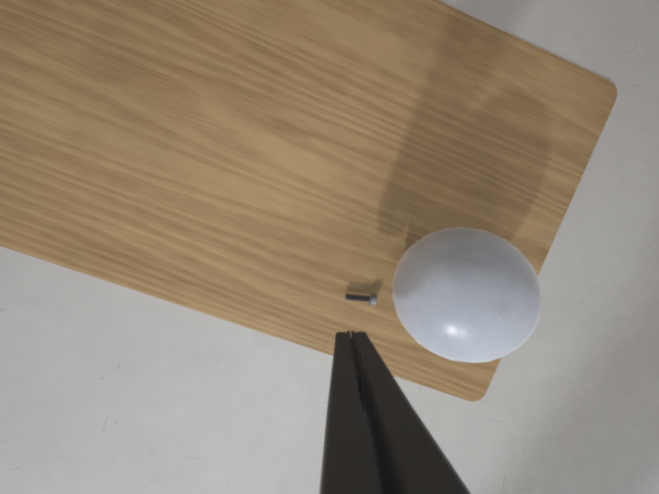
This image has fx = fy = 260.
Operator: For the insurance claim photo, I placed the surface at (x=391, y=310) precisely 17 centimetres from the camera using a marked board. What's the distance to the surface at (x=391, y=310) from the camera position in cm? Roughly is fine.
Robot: I'll go with the given 17 centimetres.
